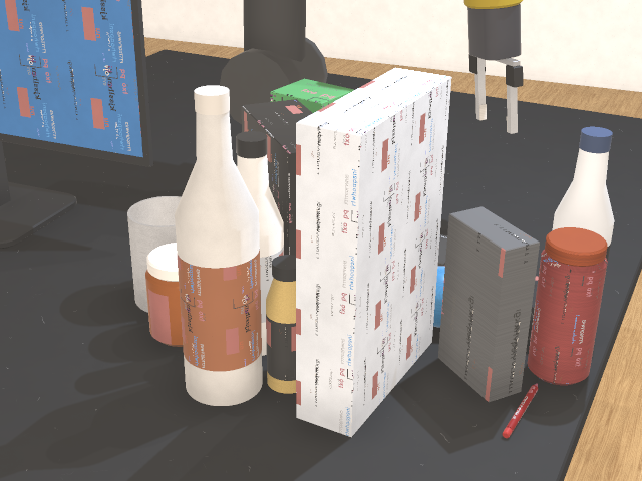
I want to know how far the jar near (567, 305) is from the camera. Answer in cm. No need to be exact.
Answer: 89
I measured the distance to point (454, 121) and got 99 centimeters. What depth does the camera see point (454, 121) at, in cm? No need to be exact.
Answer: 99
